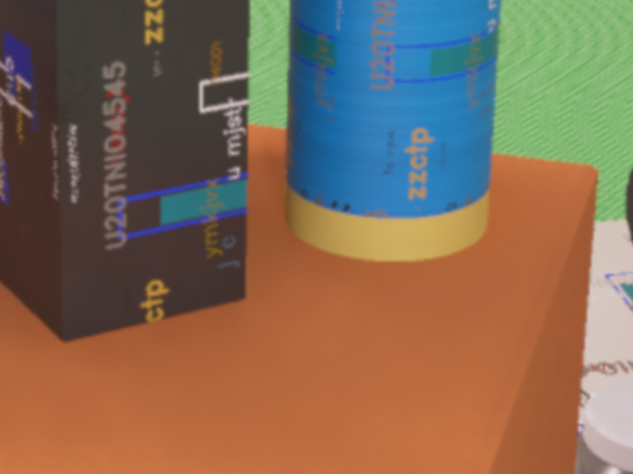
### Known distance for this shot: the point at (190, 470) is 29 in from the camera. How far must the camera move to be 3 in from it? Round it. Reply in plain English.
Going by the figure you gave, it's 26 in.

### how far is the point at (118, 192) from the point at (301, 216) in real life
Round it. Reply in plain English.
A string stretched from the point at (301, 216) to the point at (118, 192) would measure 5 in.

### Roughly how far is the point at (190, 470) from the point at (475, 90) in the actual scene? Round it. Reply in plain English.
The segment joining the point at (190, 470) and the point at (475, 90) has a length of 8 in.

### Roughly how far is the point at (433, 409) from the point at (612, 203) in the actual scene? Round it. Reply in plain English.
A straight line from the point at (433, 409) to the point at (612, 203) would be 150 in long.

